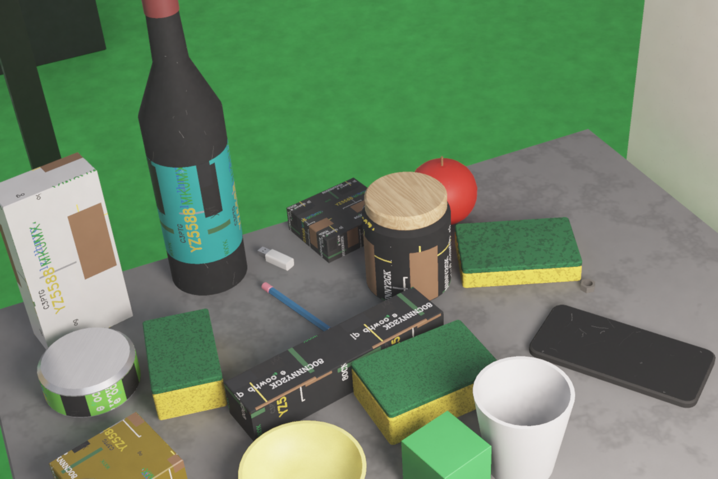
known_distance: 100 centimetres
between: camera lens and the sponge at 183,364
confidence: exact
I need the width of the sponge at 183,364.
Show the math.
Distance = 100.0 cm (given)
Edge pixels: (149, 371), (217, 356)
Size in pixels = sqrt((217 - 149)^2 + (371 - 356)^2) = 70 px
Focal length ≈ 1050 px
Real size = distance * size in pixels / focal length = 100.0 * 70 / 1050 = 6.7 cm
